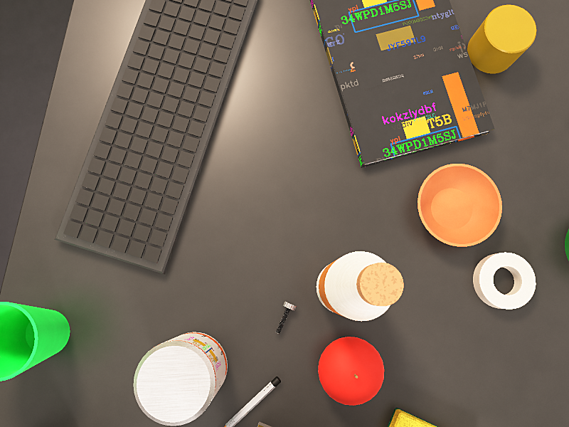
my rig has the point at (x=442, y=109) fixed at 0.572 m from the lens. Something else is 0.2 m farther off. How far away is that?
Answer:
0.772 m.
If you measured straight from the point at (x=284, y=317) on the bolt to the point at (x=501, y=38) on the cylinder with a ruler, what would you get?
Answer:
0.379 m.
